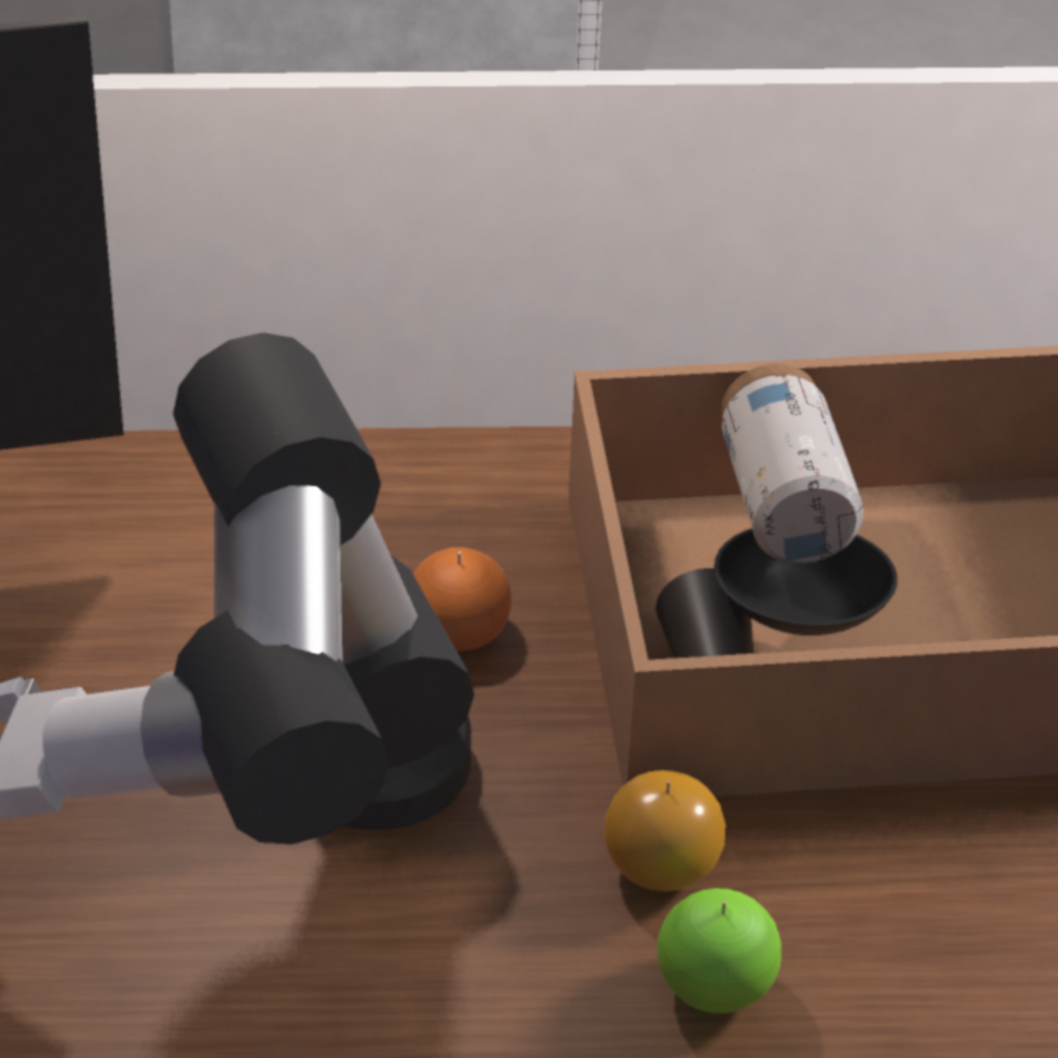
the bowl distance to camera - 1.97 m.
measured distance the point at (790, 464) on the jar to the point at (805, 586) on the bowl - 0.1 m.
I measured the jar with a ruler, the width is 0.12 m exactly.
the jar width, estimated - 0.12 m.
